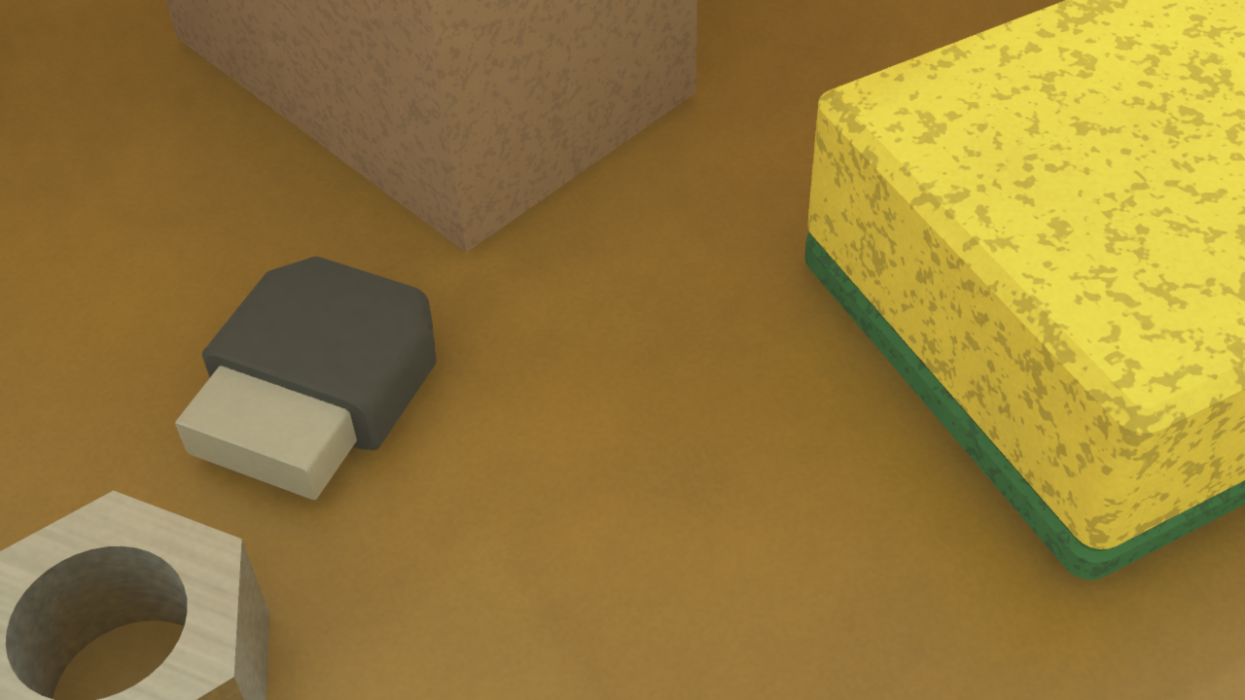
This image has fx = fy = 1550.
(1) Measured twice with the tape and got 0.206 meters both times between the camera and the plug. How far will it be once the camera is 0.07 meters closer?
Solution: That comes to 0.136 meters.
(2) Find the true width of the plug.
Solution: 0.028 meters
